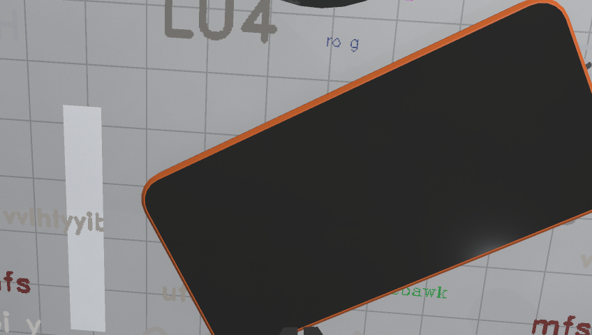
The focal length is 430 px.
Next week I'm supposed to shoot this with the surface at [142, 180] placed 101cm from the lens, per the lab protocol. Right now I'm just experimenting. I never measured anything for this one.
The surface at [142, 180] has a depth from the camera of 16cm.
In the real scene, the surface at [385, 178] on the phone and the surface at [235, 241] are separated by 6cm, point to point.
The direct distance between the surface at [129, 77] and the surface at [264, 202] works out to 7cm.
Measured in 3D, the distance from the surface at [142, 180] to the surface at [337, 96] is 8cm.
